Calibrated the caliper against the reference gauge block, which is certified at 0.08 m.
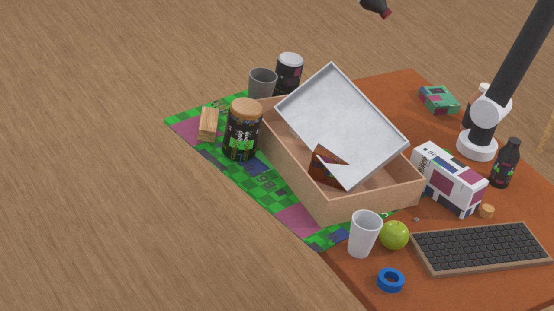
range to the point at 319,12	4.28 m
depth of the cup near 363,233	1.82 m
